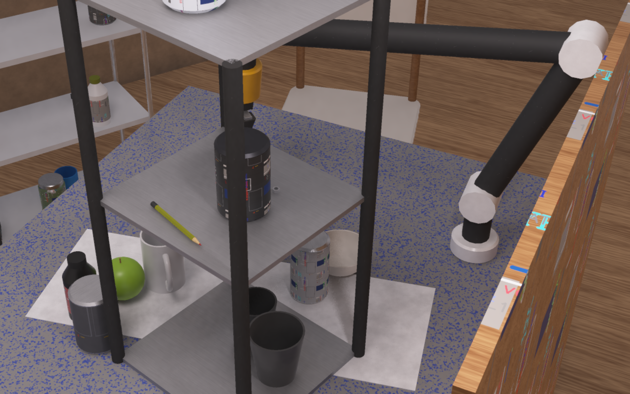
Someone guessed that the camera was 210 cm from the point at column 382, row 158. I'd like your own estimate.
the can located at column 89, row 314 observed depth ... 144.4 cm.
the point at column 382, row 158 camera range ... 197.3 cm.
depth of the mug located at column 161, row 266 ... 158 cm.
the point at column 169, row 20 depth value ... 105.5 cm.
